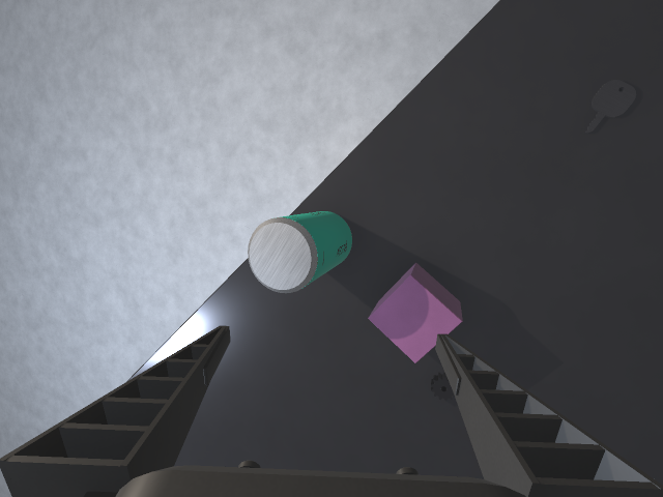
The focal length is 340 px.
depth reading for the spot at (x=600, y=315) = 330 mm.
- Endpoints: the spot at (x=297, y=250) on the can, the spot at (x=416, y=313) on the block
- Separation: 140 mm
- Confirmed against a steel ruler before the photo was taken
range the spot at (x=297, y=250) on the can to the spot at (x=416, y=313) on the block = 140 mm.
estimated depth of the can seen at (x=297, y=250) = 309 mm.
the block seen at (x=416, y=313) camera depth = 350 mm.
